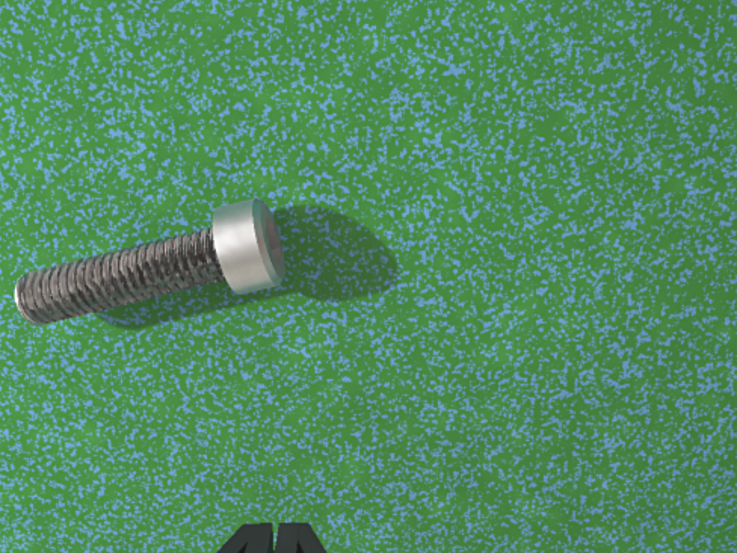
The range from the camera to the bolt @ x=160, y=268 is 7.2 in.
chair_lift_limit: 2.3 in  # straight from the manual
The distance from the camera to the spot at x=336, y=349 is 8.6 in.
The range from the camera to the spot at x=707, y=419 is 8.9 in.
